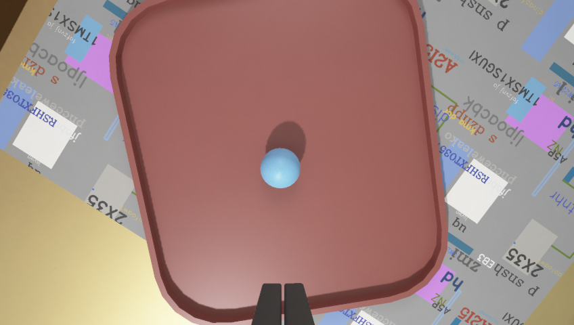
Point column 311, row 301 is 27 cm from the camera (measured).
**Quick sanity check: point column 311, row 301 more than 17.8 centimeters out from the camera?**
yep

